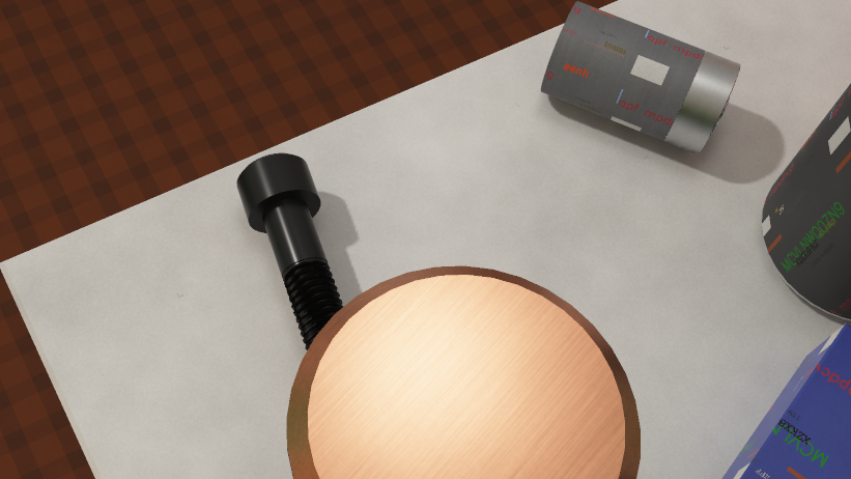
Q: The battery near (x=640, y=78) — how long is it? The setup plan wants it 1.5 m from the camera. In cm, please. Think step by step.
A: Depth ≈ 31.7 cm
Edges: (555, 44), (724, 111)
Apparent span = sqrt((724 - 555)^2 + (111 - 44)^2) = 182 px
Focal length ≈ 940 px
Physical span = depth * apparent span / focal length = 31.7 * 182 / 940 = 6.1 cm
